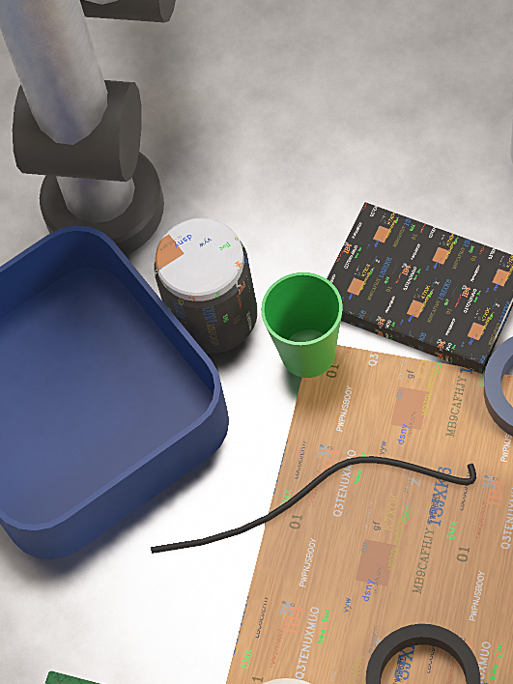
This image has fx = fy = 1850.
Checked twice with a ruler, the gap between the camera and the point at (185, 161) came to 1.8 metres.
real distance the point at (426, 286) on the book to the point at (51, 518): 0.4 metres
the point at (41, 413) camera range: 1.7 metres
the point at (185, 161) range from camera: 1.8 metres
